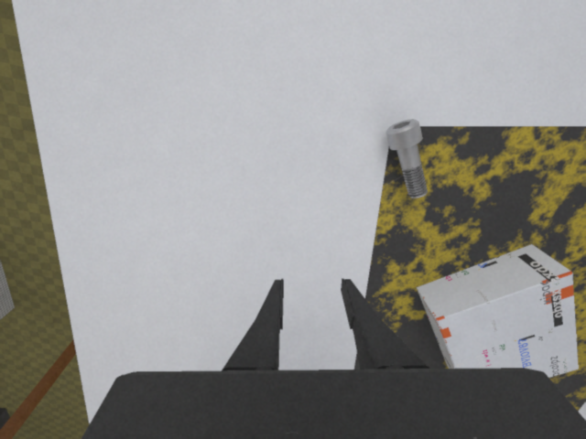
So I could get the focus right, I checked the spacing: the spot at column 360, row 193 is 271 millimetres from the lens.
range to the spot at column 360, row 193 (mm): 271
